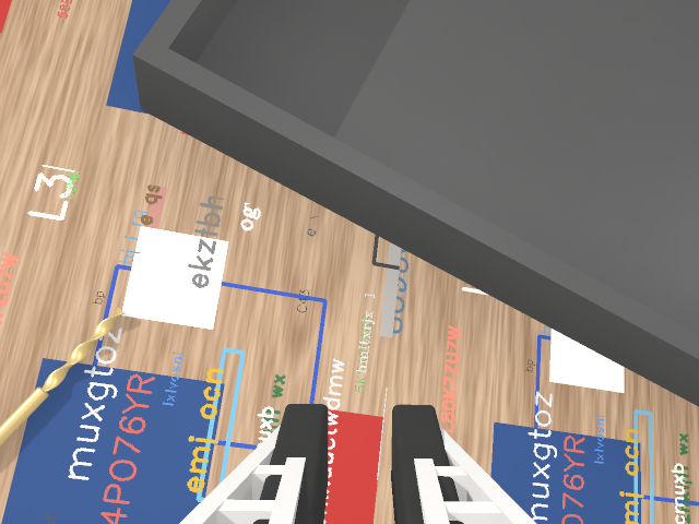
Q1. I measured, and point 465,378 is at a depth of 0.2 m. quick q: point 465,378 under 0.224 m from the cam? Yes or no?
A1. Yes.

